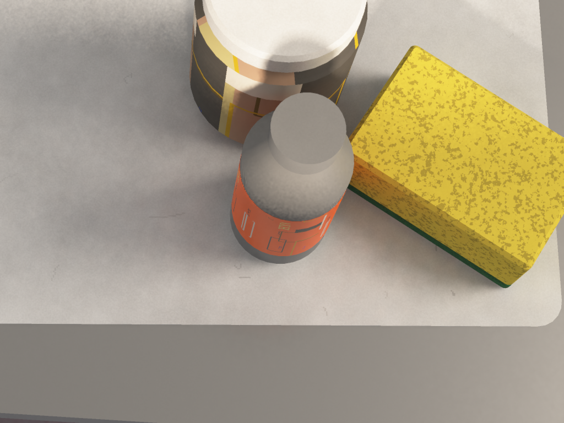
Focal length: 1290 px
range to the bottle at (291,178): 0.52m
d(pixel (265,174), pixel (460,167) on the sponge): 0.11m
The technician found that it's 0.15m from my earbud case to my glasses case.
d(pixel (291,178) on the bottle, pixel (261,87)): 0.05m
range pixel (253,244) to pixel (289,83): 0.09m
